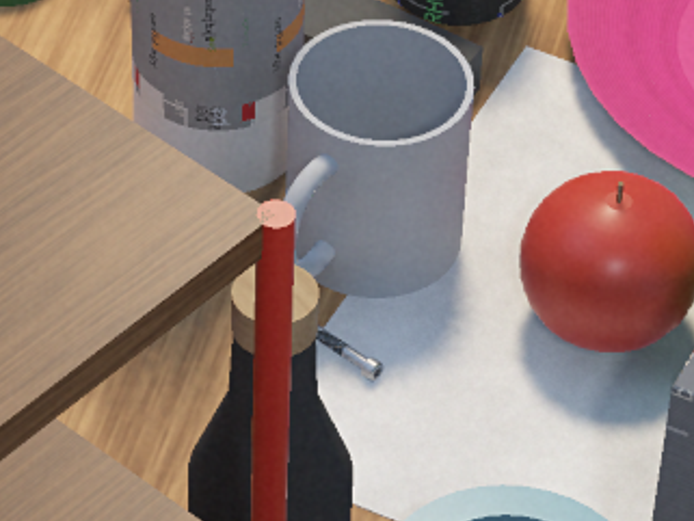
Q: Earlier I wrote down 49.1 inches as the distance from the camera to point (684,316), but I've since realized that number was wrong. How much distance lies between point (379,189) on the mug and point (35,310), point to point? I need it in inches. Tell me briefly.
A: Straight line: 18.1 inches.
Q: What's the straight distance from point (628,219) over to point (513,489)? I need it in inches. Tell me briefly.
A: Somewhere around 5.6 inches.
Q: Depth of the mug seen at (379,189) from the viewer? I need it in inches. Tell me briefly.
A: Depth: 57 inches.
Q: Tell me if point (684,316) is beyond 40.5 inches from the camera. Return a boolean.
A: True
